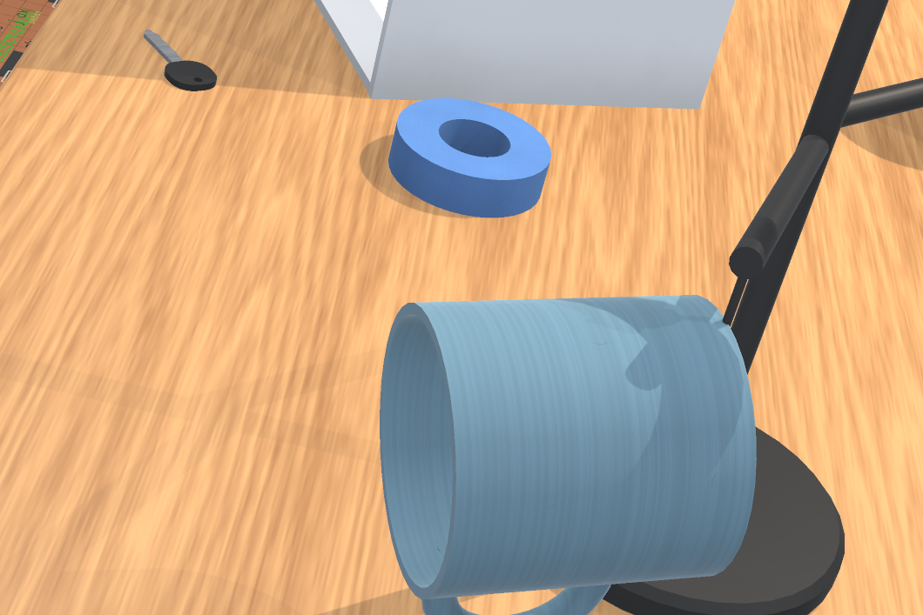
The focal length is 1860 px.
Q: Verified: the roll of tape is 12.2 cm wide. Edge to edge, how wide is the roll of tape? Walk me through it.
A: Actual size = 12.2 cm (as stated)
Answer: 12.2 cm
